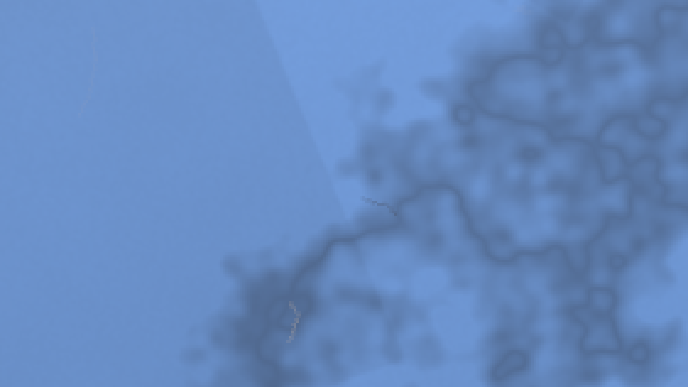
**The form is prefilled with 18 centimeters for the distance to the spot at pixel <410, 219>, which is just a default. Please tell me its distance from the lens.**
That's 16.4 centimeters.

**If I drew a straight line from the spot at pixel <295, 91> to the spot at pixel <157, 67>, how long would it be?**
I get 1.5 centimeters.

